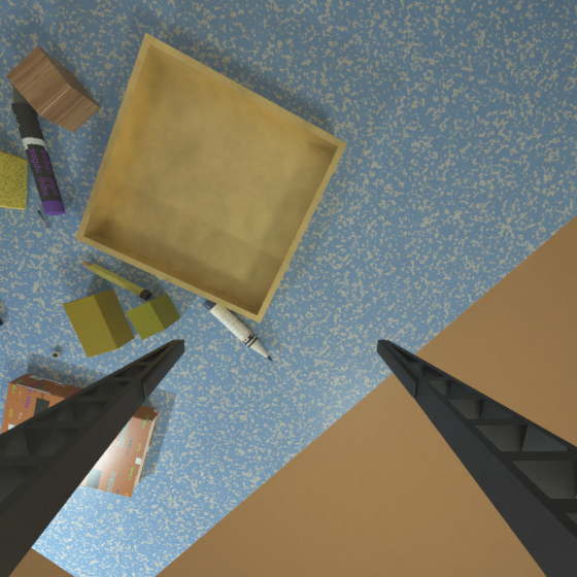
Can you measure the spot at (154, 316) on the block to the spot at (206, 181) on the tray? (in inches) 6.3 inches.
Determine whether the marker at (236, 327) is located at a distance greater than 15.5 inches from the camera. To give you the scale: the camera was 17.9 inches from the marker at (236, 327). Yes.
